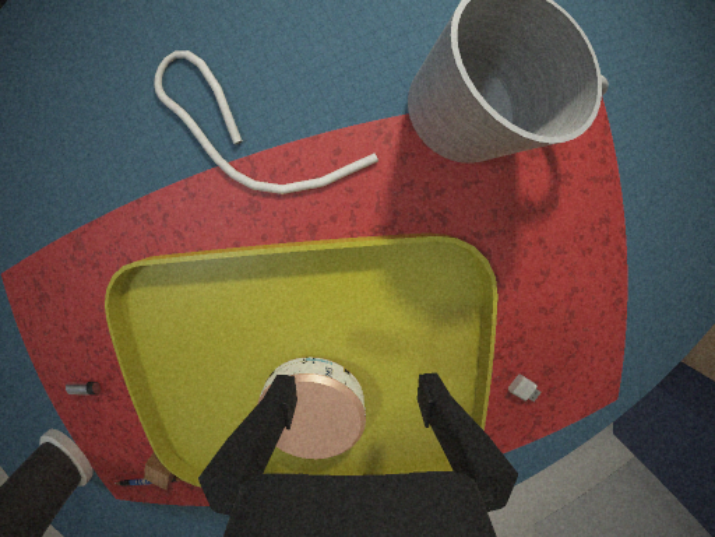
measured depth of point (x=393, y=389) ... 26.6 cm
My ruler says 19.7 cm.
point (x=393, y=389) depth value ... 19.7 cm
